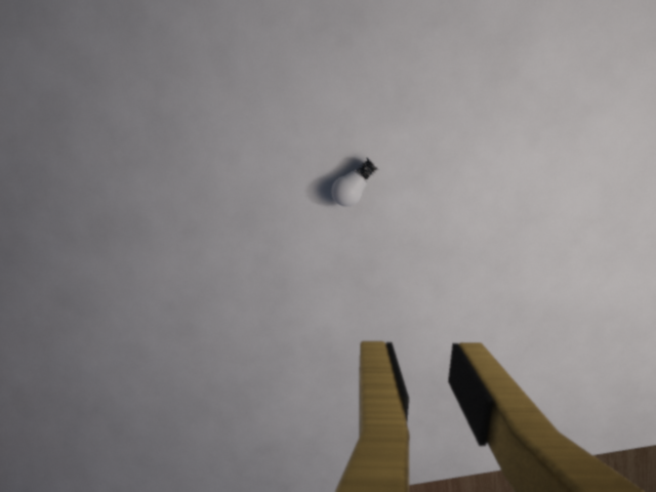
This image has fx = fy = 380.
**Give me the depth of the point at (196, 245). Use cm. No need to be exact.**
38 cm

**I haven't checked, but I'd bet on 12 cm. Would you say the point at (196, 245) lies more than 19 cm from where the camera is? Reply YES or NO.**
YES

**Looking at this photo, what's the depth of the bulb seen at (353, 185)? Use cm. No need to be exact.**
34 cm

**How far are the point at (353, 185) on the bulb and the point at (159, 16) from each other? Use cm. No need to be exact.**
22 cm

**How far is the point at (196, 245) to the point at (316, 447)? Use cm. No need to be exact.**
27 cm

